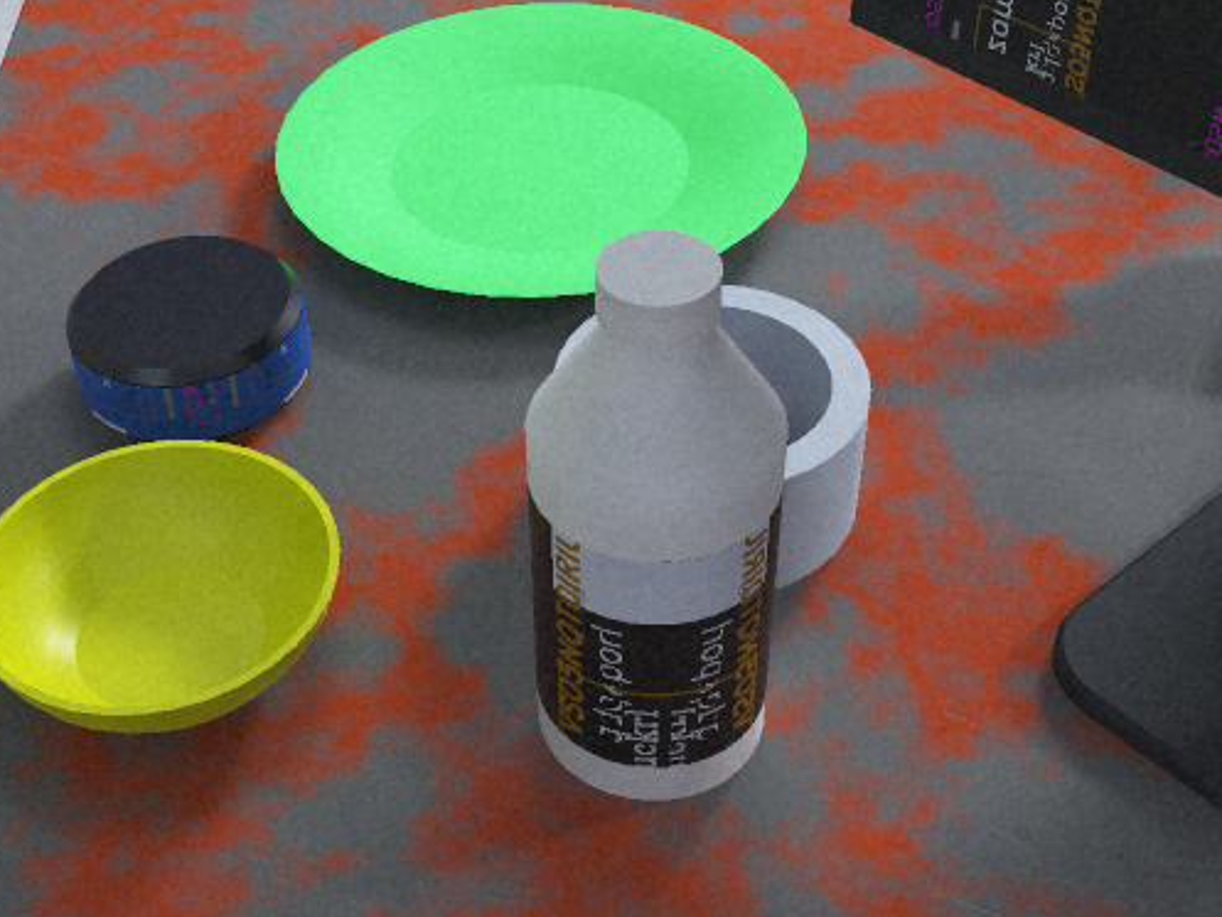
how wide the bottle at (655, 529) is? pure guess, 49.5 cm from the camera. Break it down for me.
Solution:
Depth ≈ 45.7 cm
Edges: (529, 516), (780, 516)
Span in the image = 780 − 529 = 251 px
Focal length ≈ 1790 px
Real span = depth × span in the image ÷ focal length = 45.7 × 251 ÷ 1790 = 6.4 cm
